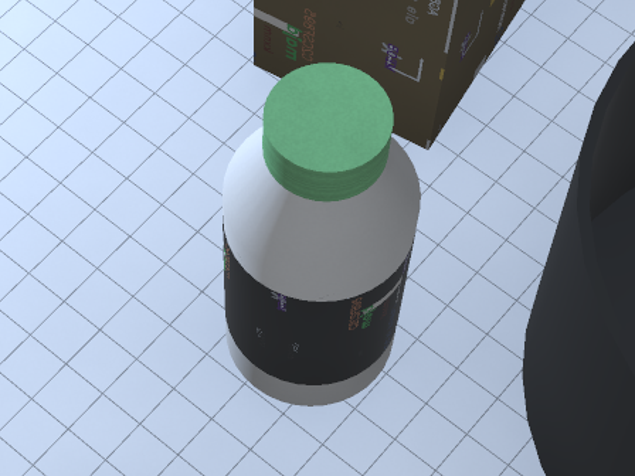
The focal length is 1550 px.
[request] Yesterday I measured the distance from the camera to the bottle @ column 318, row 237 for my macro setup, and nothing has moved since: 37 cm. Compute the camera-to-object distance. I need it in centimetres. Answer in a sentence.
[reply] In camera coordinates, the bottle @ column 318, row 237 has a depth of 37 centimetres.
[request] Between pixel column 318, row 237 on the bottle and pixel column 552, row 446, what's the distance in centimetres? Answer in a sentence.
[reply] The distance from pixel column 318, row 237 on the bottle to pixel column 552, row 446 is 10 centimetres.
